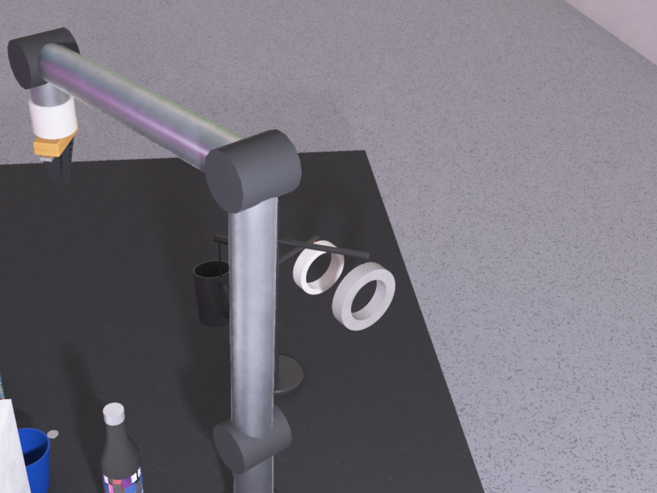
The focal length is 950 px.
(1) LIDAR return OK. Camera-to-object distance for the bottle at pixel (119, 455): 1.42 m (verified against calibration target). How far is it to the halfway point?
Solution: That would be 0.71 m.
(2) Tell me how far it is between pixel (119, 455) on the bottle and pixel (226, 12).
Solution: I get 4.29 m.
